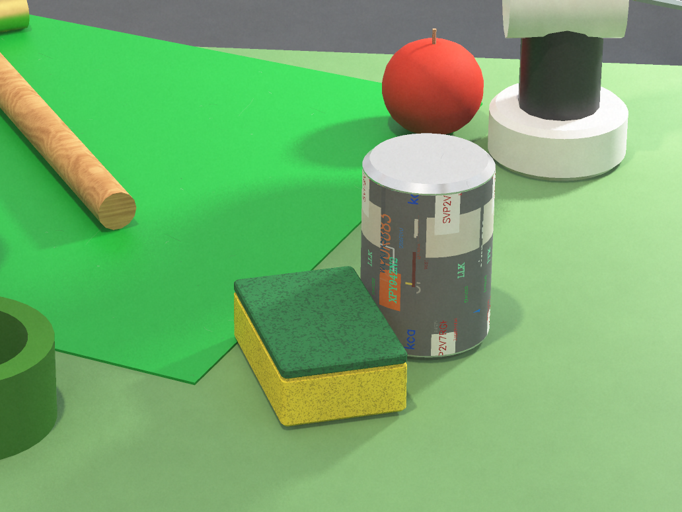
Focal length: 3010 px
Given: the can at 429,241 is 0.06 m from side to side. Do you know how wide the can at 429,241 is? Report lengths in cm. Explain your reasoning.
True span ≈ 6.0 cm, as given
So the width is 6.0 cm.
